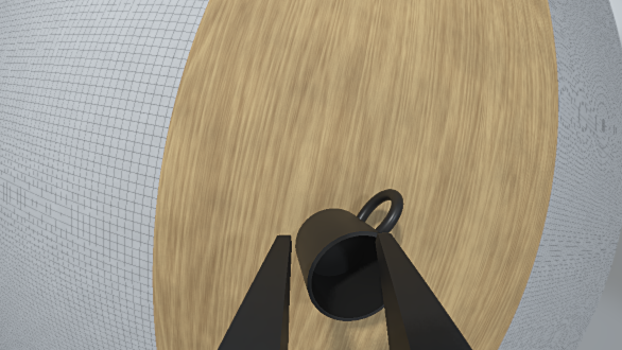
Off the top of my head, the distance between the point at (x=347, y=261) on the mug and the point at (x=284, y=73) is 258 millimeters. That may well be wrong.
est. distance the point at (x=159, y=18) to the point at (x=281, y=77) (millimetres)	1091
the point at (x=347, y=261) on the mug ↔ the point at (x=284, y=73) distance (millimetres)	194
